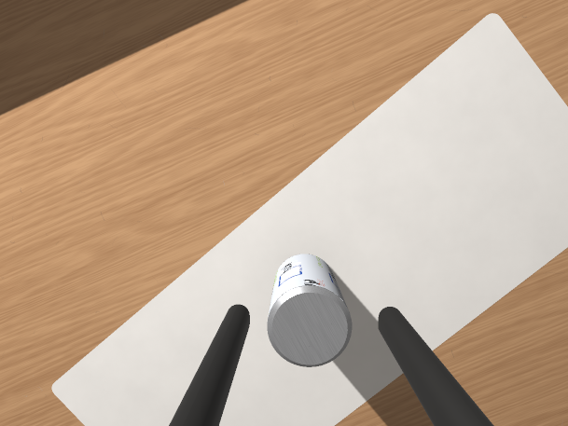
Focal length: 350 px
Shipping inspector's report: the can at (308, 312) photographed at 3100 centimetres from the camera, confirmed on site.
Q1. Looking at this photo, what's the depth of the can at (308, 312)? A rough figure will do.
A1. That 3100 centimetres doesn't fit this picture. I'd estimate 27 centimetres.

